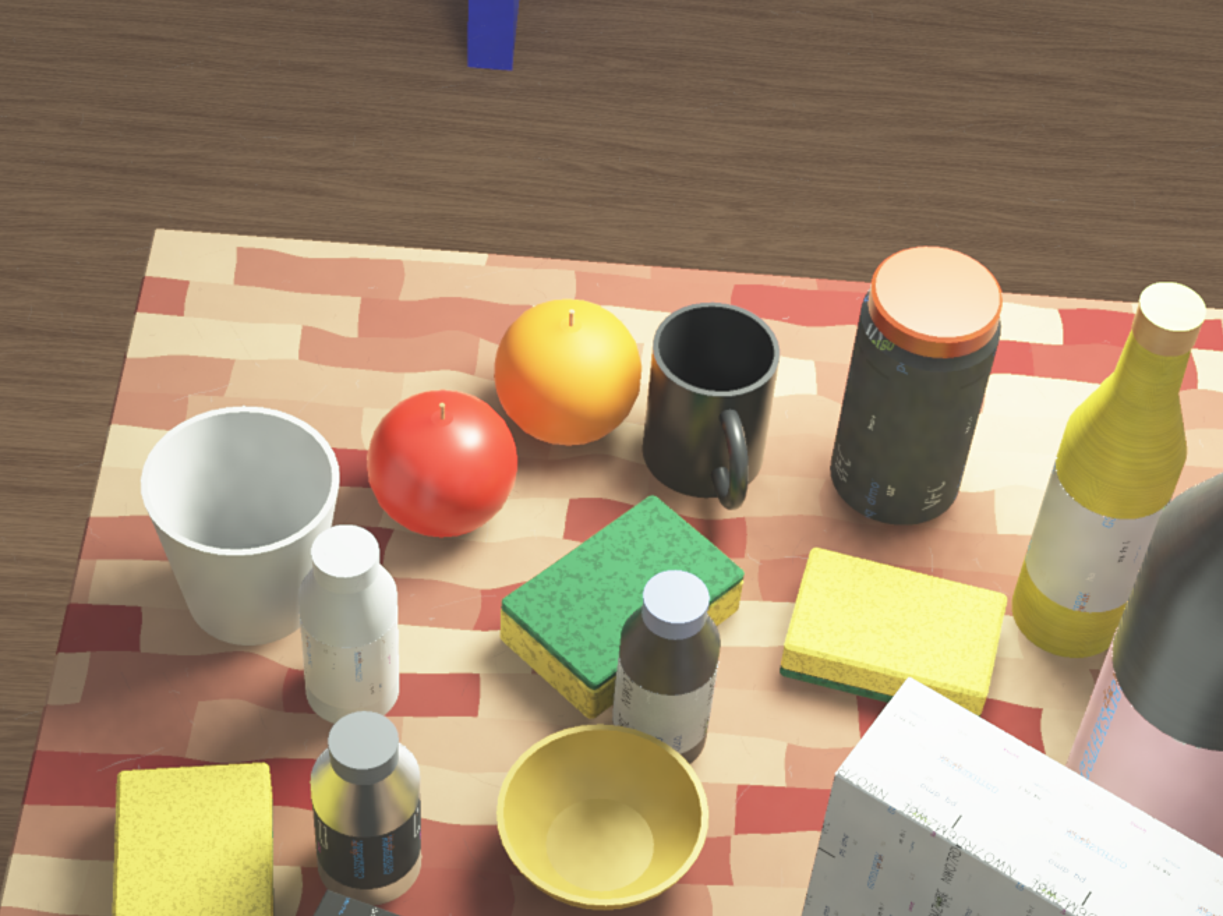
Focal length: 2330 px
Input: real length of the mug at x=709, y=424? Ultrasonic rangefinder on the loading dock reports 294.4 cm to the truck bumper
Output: 10.4 cm end to end.
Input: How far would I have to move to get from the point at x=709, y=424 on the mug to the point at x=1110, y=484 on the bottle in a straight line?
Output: Somewhere around 22 cm.
